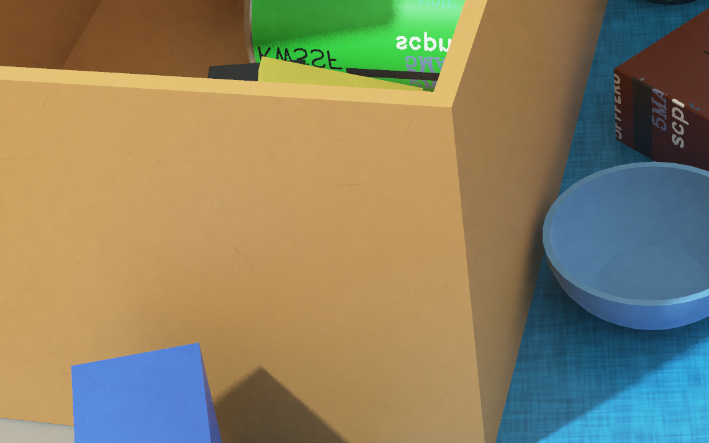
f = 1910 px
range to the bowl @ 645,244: 30.7 inches
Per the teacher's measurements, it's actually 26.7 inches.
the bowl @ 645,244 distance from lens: 26.7 inches
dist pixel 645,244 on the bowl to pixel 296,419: 5.8 inches
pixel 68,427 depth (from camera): 25.5 inches
